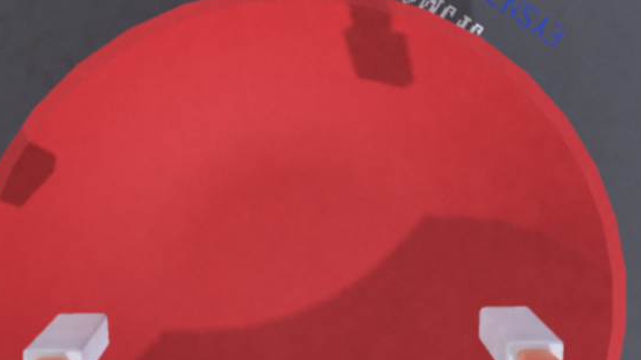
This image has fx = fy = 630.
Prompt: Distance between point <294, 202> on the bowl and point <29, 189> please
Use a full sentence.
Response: The direct distance between point <294, 202> on the bowl and point <29, 189> works out to 6.6 cm.

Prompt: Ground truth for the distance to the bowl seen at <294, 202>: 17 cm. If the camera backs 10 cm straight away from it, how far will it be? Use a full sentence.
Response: It works out to 27 cm.

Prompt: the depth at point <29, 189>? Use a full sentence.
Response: The camera sees point <29, 189> at a depth of 13.8 cm.

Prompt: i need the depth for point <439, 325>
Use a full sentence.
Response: Point <439, 325> has a depth from the camera of 17.6 cm.

